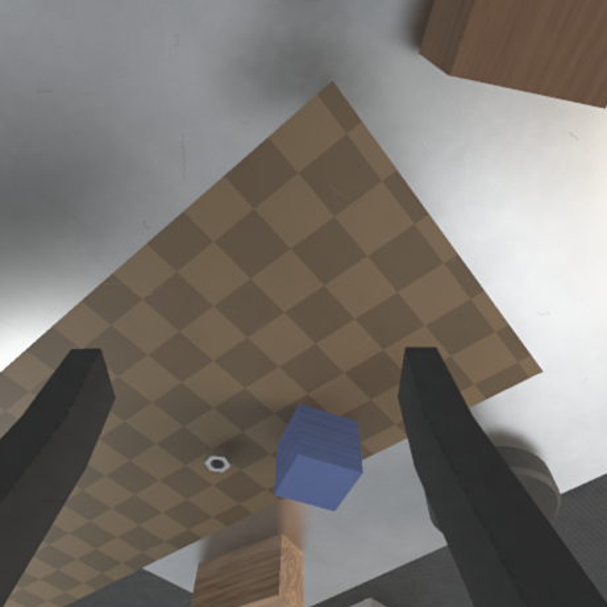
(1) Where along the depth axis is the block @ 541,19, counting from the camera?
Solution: 16 cm
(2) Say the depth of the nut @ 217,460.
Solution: 36 cm
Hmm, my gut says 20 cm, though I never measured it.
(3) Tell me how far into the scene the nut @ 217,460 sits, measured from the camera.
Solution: 36 cm
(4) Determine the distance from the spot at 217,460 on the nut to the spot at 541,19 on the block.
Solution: 31 cm
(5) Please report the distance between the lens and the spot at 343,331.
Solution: 30 cm
